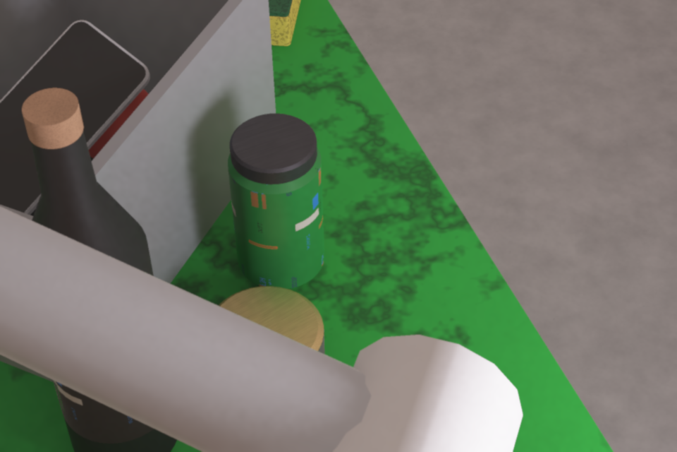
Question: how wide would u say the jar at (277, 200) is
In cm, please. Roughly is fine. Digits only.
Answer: 7

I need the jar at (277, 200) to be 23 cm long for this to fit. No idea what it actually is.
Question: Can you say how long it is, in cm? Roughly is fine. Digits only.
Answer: 13

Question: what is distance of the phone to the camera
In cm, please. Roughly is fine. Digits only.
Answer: 93

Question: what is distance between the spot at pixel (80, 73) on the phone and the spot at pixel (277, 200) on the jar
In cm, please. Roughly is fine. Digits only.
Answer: 17

